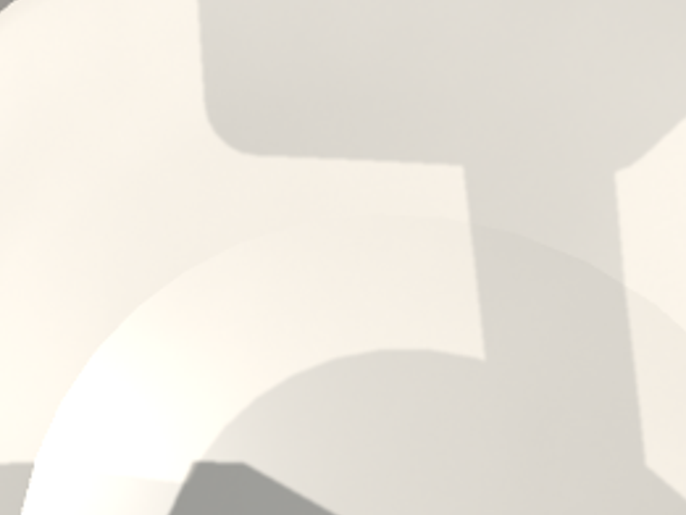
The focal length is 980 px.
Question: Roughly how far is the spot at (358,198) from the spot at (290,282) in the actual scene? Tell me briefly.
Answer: Around 0.6 inches.

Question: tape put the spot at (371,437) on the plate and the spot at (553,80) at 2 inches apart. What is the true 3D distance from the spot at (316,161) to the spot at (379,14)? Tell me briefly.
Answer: 0.8 inches

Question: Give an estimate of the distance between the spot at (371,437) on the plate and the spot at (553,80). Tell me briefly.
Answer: Straight line: 2 inches.

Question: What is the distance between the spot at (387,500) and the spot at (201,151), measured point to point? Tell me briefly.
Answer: 2.2 inches

